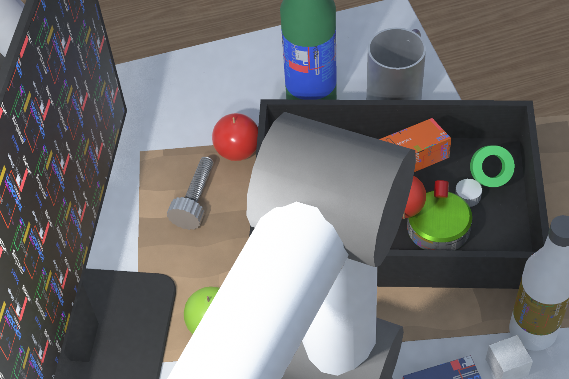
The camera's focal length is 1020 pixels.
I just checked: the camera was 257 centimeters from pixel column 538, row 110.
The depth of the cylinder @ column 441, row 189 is 128 centimeters.
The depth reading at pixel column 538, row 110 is 257 centimeters.
